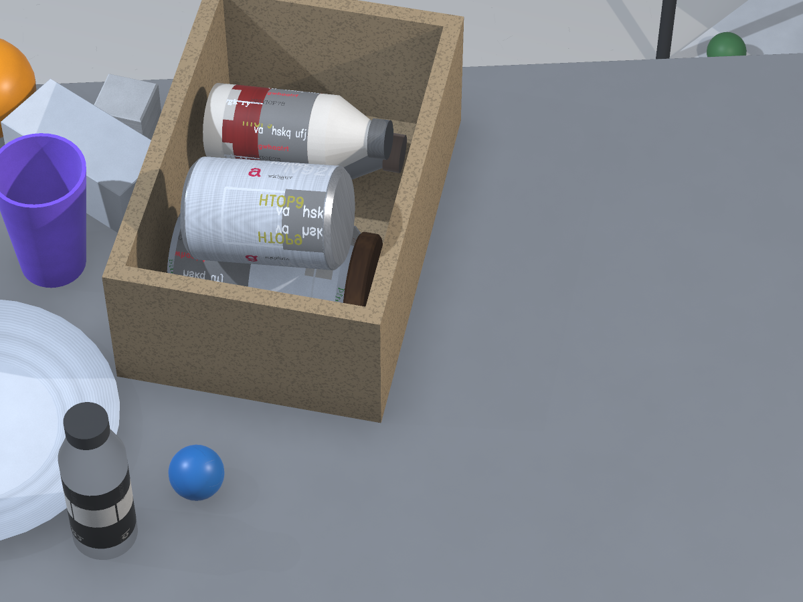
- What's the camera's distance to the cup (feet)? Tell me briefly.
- Roughly 6 feet.
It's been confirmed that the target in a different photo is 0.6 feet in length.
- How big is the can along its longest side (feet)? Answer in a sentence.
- It comes to about 0.4 feet.
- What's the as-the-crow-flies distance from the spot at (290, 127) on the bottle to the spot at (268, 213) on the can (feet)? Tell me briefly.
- About 0.4 feet apart.
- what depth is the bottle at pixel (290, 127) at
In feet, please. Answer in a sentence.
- That's 6.2 feet.
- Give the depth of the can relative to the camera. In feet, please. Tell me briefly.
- Approximately 5.8 feet.
